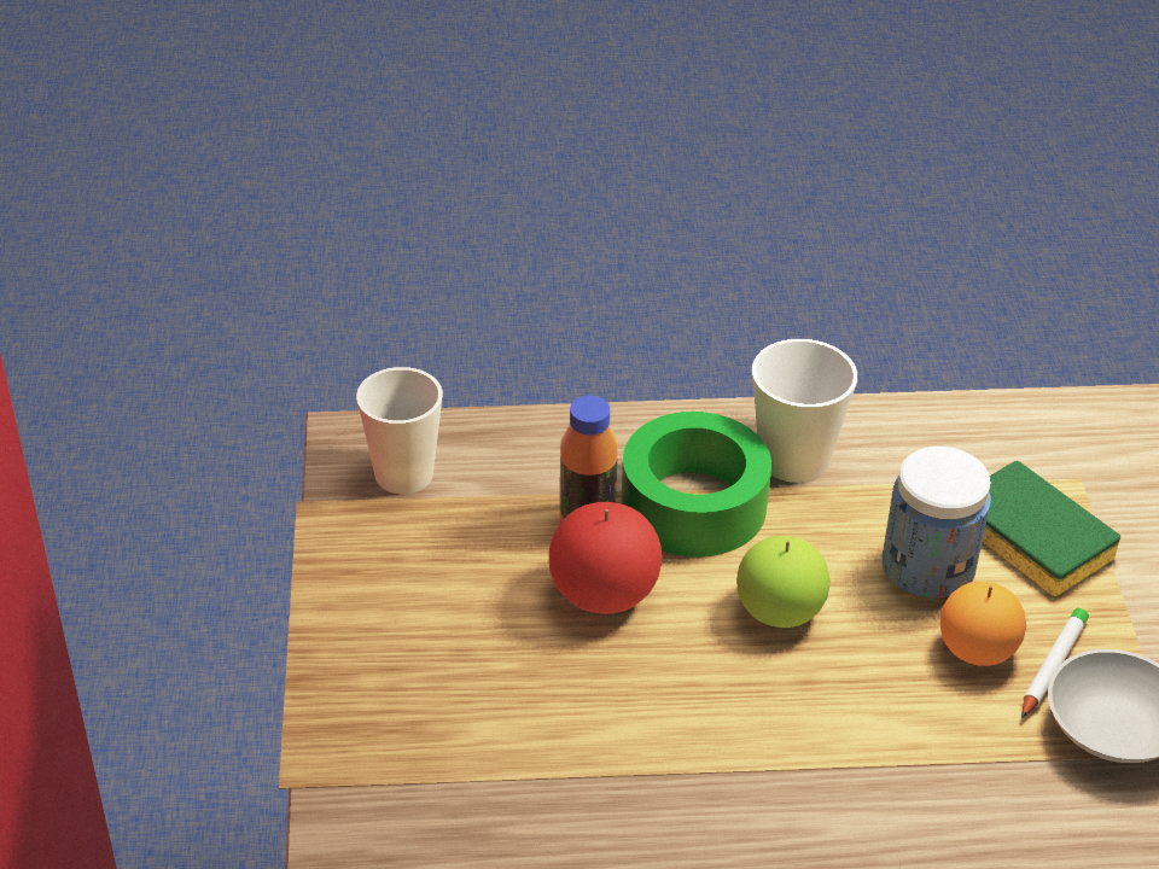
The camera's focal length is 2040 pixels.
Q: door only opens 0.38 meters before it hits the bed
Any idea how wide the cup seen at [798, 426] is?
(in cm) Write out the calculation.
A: Depth ≈ 158.8 cm
Edges: (756, 410), (846, 410)
Span in the image = 846 - 756 = 90 px
Real span = depth × span in the image / focal length = 158.8 × 90 / 2040 = 7.0 cm
